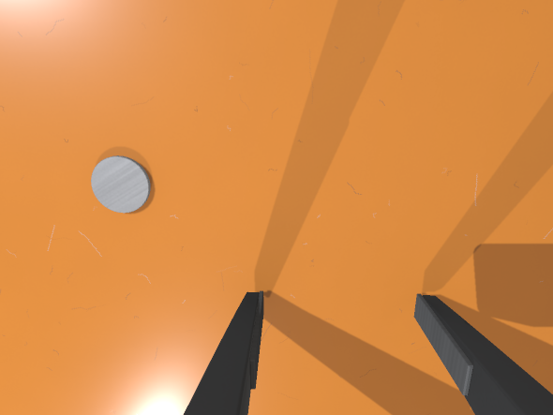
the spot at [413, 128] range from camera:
11.9 centimetres
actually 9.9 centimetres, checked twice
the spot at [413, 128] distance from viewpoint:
9.9 centimetres
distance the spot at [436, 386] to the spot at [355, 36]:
11.9 centimetres
